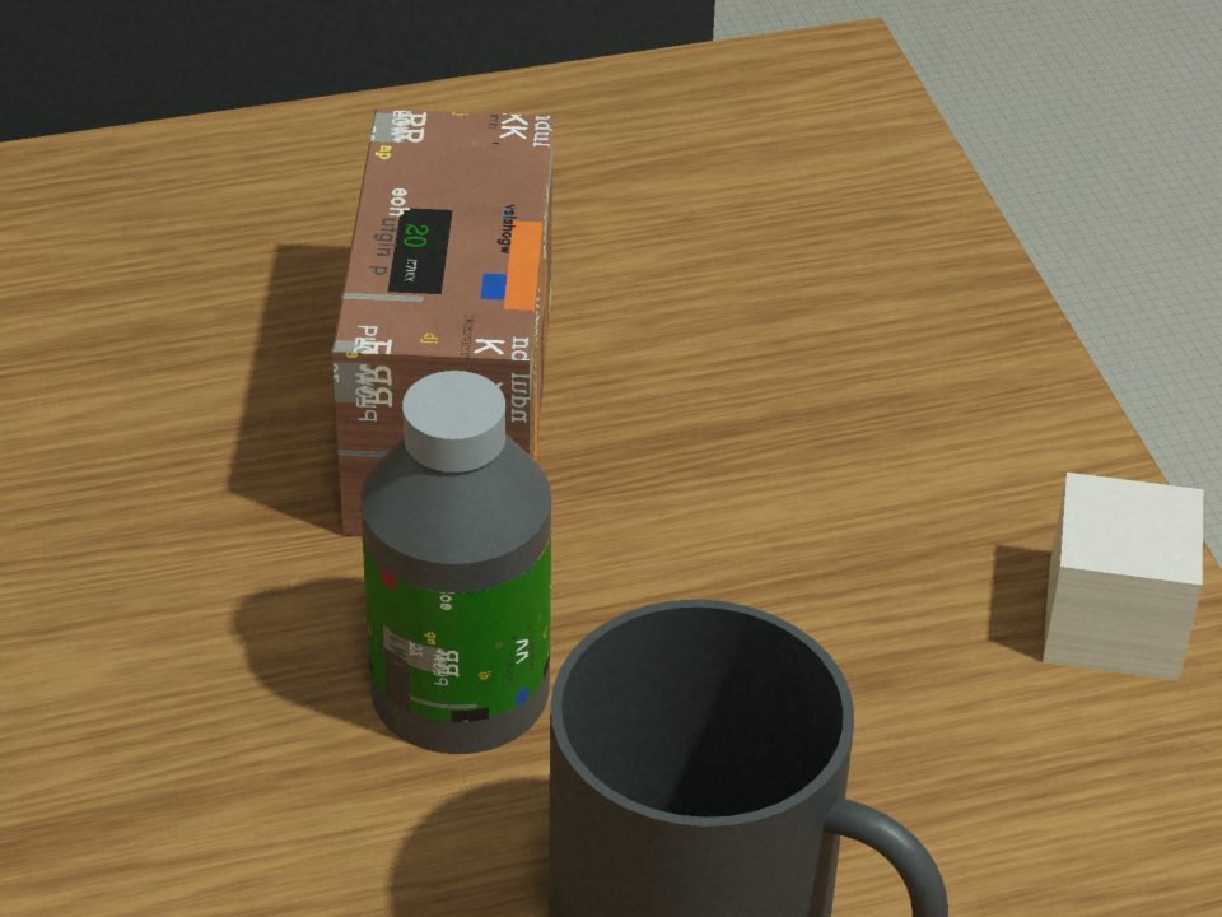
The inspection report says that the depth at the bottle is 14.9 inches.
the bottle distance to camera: 14.9 inches.
